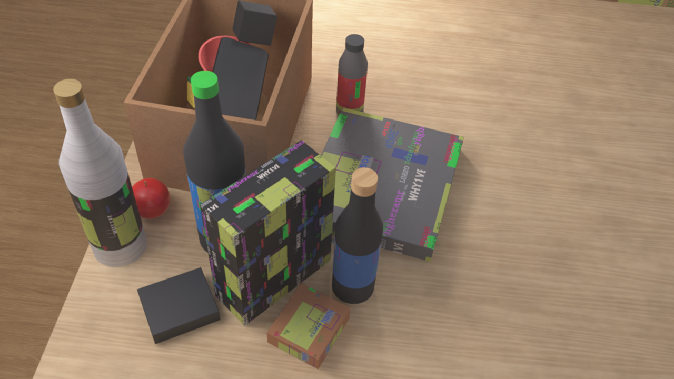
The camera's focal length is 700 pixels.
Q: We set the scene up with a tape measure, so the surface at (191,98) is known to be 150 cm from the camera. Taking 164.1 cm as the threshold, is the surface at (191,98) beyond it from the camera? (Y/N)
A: N.
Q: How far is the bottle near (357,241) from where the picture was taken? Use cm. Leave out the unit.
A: 119.8
